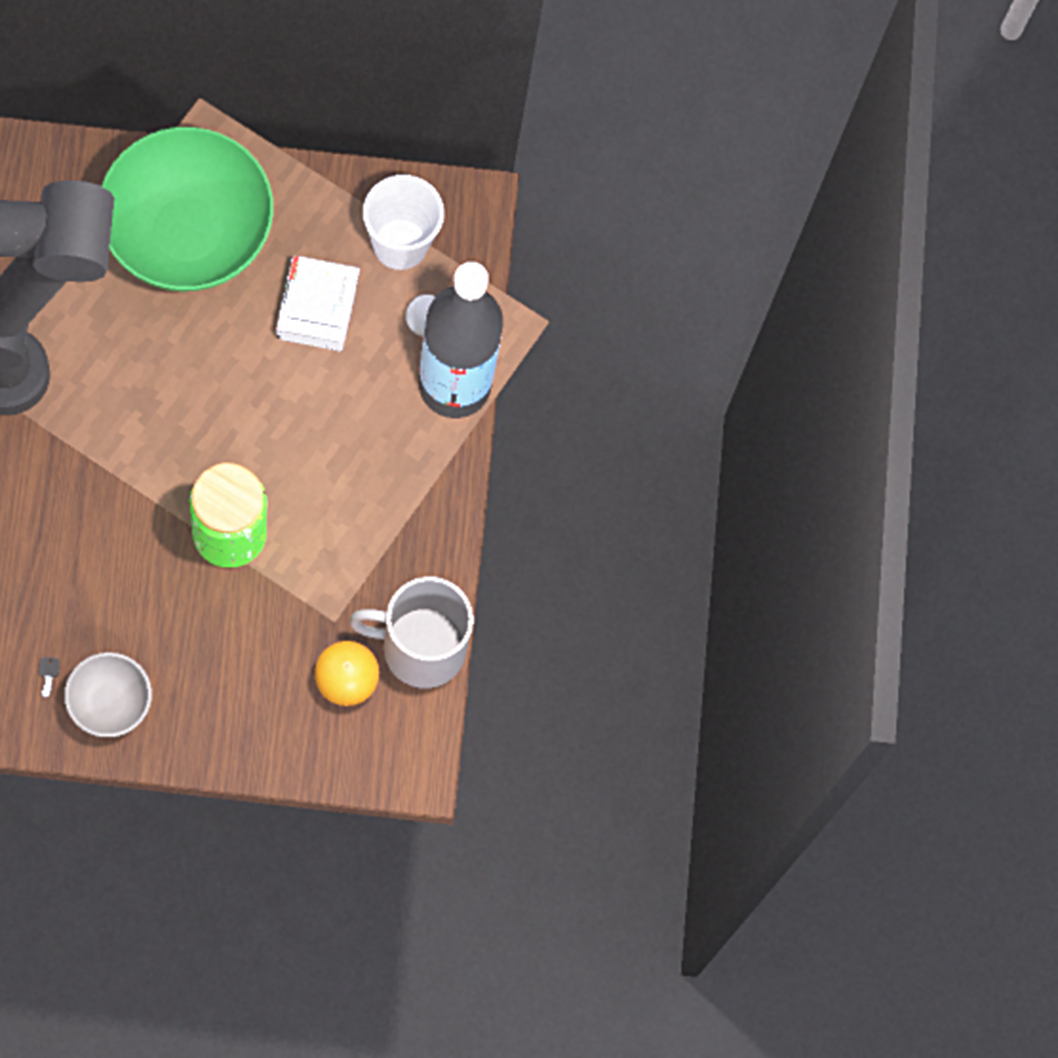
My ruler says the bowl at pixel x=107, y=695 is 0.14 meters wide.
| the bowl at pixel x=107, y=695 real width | 0.14 meters |
